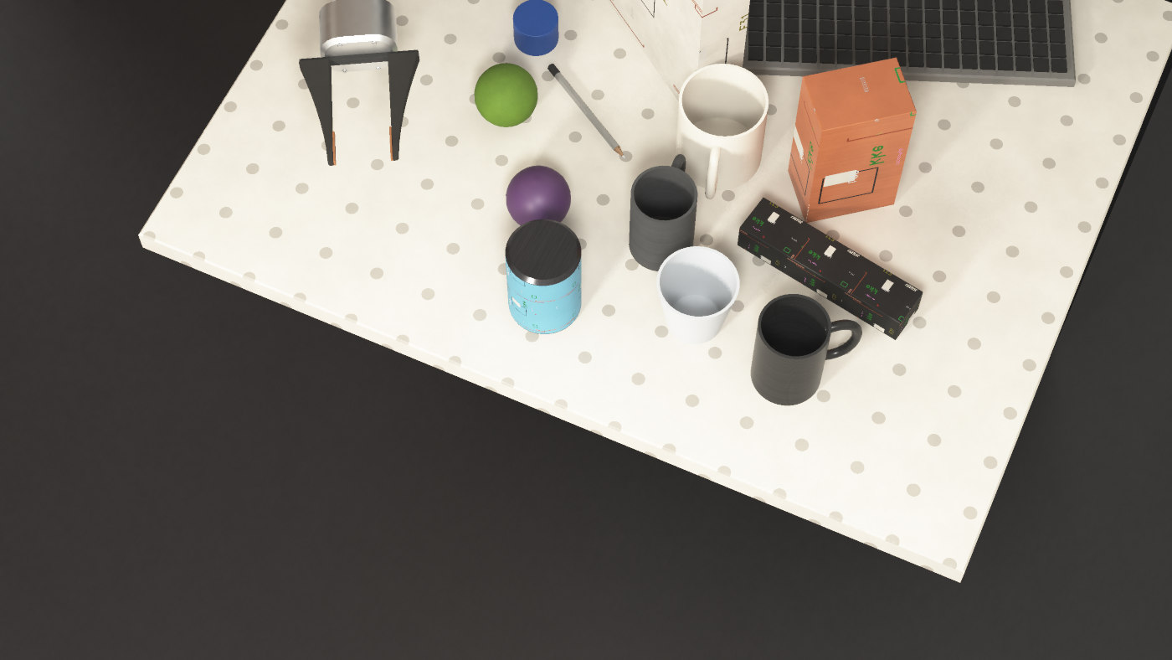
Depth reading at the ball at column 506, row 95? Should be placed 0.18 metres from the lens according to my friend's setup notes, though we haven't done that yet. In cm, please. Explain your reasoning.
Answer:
Physical span ≈ 6.6 cm
Edges: (483, 72), (528, 117)
Span in the image = sqrt((528 - 483)^2 + (117 - 72)^2) = 64 px
Focal length ≈ 2190 px
Distance = focal length * physical span / span in the image = 2190 * 6.6 / 64 = 225.8 cm
